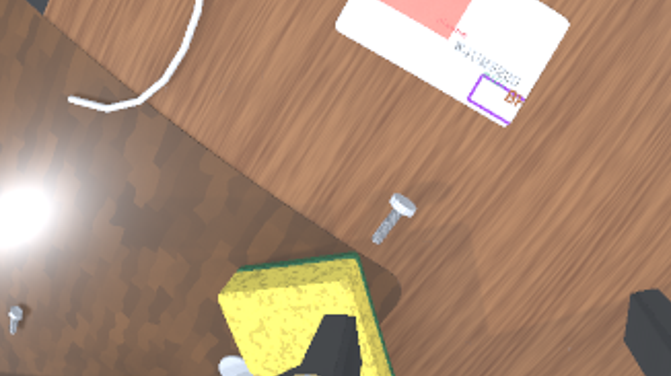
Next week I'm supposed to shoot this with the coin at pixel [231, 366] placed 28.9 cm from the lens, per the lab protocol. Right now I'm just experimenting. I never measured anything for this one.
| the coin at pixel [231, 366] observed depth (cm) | 27 |
